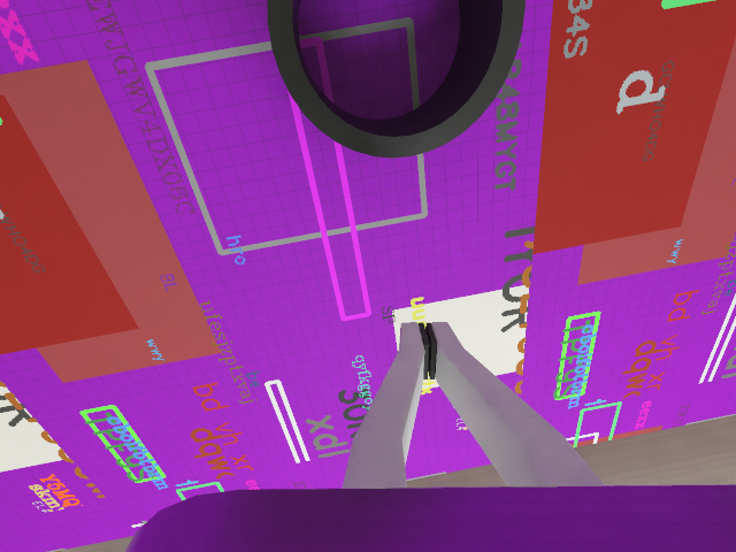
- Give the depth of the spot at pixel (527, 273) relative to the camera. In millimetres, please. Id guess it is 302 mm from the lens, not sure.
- 257 mm
